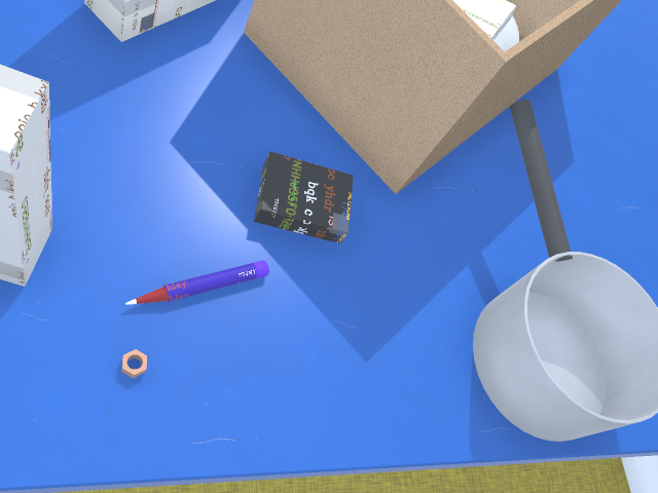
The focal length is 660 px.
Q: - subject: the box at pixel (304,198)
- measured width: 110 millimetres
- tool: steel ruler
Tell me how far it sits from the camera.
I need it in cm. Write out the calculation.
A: True size ≈ 11.0 cm (from the question)
Edge pixels: (260, 186), (349, 209)
Apparent size = √((349 − 260)² + (209 − 186)²) = 92 px
Distance = focal length × true size / apparent size = 660 × 11.0 / 92 = 78.9 cm
